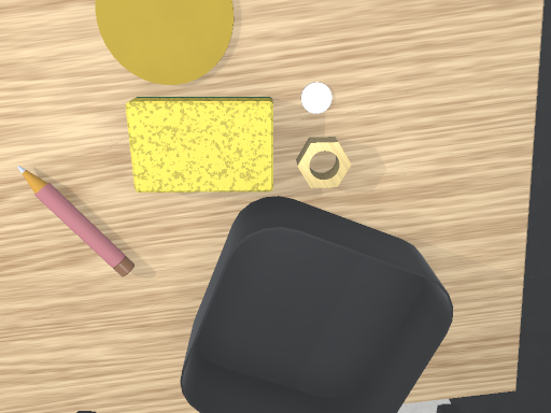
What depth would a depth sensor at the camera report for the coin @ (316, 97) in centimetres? About 38.2 cm from the camera.
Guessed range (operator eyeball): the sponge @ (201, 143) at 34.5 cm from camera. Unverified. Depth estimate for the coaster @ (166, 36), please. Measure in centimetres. 36.1 cm.
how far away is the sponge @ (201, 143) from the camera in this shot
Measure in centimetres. The sponge @ (201, 143) sits about 36.7 cm away.
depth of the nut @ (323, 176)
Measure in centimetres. 39.6 cm, roughly.
